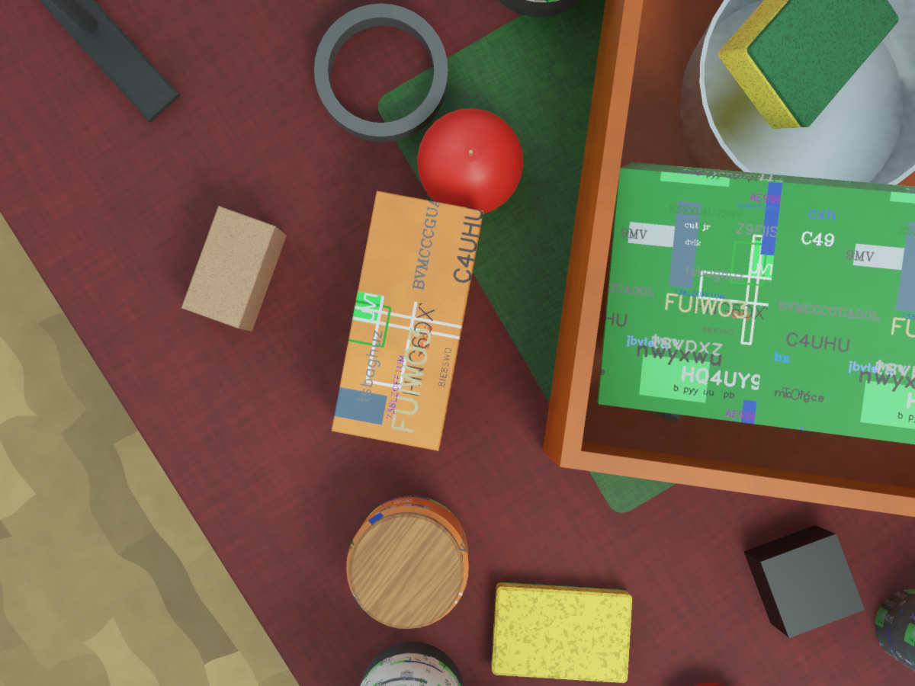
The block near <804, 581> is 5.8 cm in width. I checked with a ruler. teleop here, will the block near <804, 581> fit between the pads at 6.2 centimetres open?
Yes
